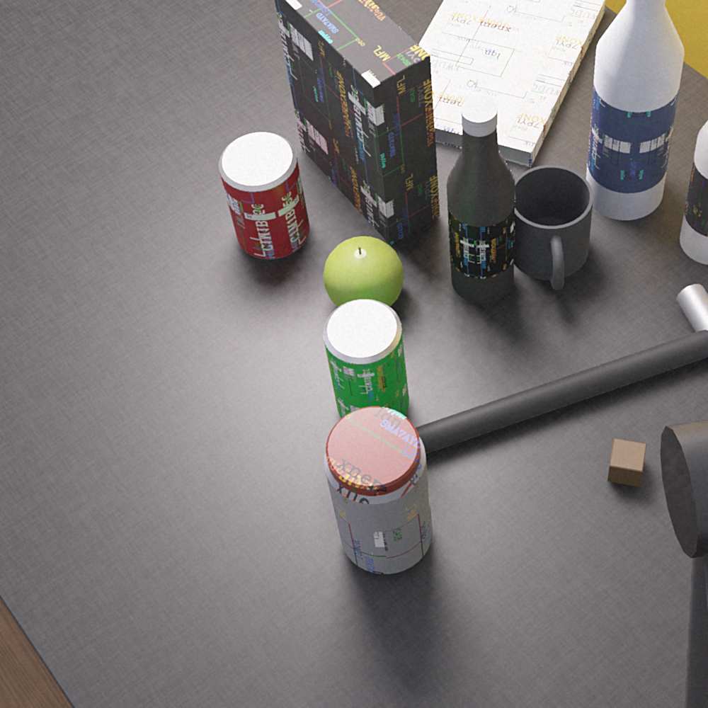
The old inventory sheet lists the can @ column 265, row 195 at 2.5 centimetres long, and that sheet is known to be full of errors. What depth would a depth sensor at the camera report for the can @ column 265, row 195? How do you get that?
Physical span ≈ 12.5 cm
Edges: (252, 133), (276, 257)
Span in pixels = √((276 - 252)² + (257 - 133)²) = 126 px
Focal length ≈ 1330 px
Depth = focal length × physical span / span in pixels = 1330 × 12.5 / 126 = 131.9 cm
